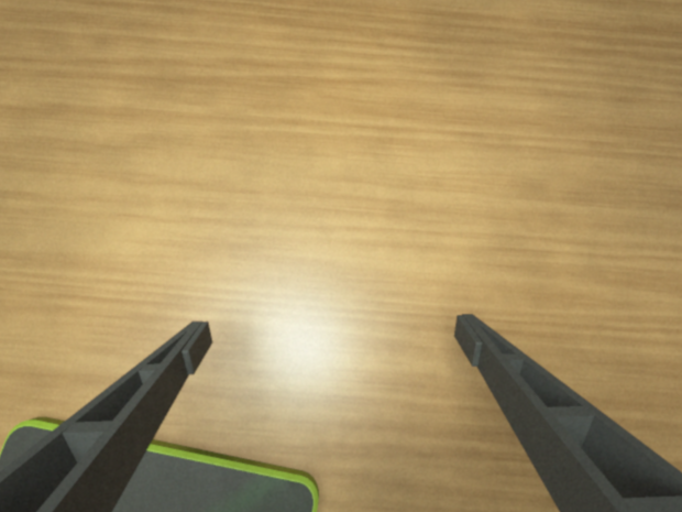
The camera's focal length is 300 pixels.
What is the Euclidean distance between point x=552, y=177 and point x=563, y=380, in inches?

4.4

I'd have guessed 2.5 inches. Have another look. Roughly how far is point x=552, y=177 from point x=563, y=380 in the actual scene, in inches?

4.4

